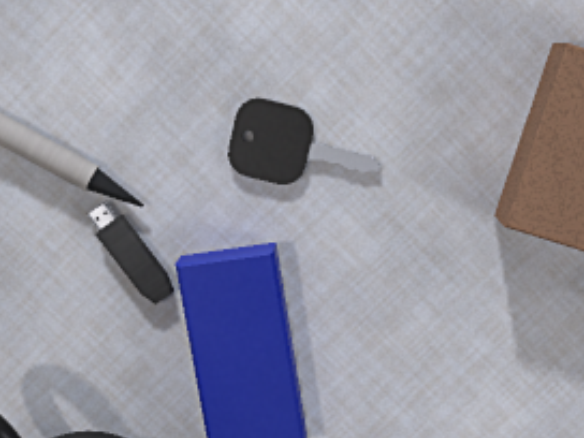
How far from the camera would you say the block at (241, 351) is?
I'd estimate 39.5 cm.

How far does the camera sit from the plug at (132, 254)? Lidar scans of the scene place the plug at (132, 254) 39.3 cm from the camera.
39.3 cm from the camera.

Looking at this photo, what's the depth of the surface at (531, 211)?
36.5 cm.

